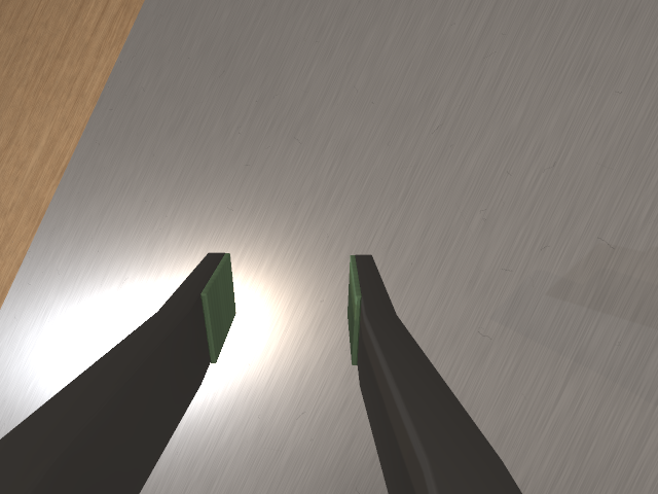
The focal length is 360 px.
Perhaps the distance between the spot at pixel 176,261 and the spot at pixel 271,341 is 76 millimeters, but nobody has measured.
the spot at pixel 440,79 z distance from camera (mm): 179
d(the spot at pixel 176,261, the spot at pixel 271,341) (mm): 87
